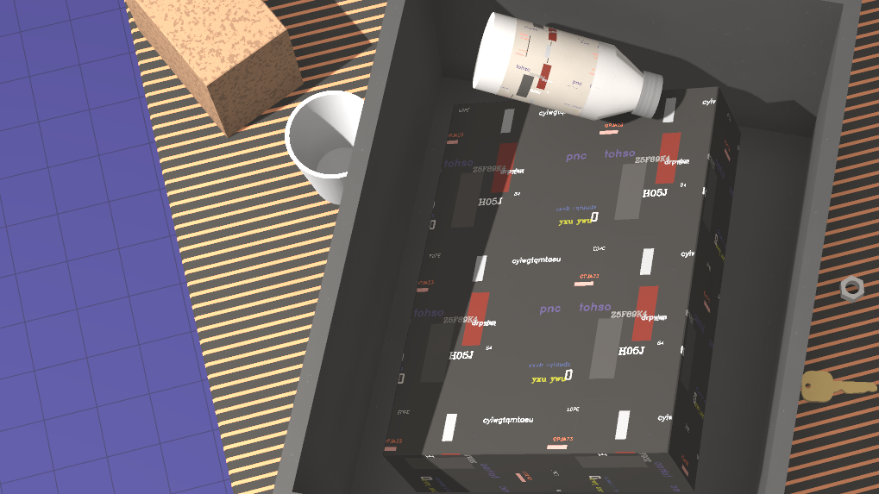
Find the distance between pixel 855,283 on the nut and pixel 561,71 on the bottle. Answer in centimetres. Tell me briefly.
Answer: About 29 cm apart.
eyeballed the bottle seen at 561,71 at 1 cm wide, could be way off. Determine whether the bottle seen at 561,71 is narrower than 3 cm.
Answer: no
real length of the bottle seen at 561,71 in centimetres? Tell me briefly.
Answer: I'd say 12 cm.
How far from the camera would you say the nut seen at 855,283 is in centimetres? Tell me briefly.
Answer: The camera is 156 cm from the nut seen at 855,283.
